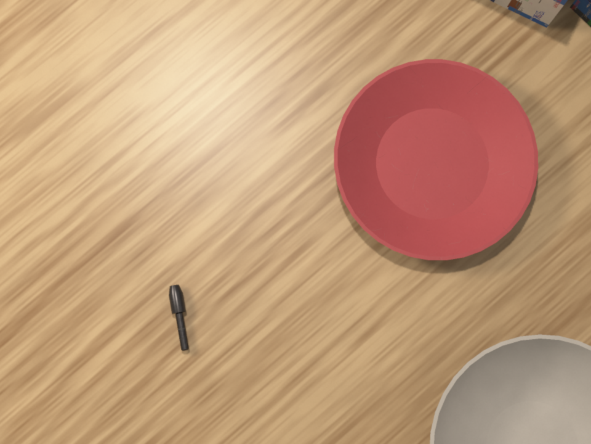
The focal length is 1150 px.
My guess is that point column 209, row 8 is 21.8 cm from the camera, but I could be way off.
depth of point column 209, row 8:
94.6 cm.
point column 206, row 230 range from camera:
92 cm.
